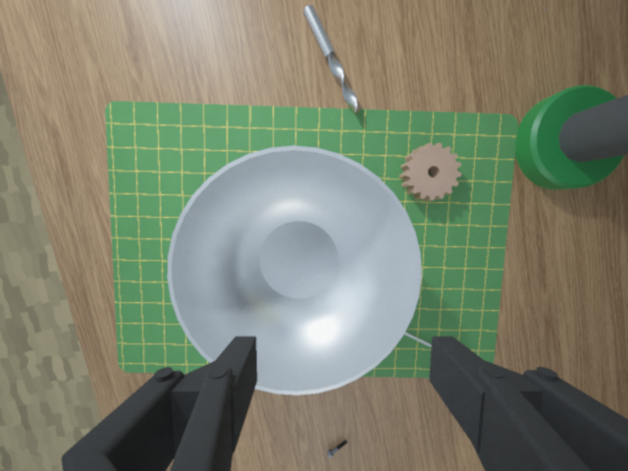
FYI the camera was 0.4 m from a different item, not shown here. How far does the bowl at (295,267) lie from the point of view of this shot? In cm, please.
25.3cm
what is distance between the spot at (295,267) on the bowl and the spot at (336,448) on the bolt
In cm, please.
20.1cm
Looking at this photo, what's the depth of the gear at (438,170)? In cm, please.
23.6cm
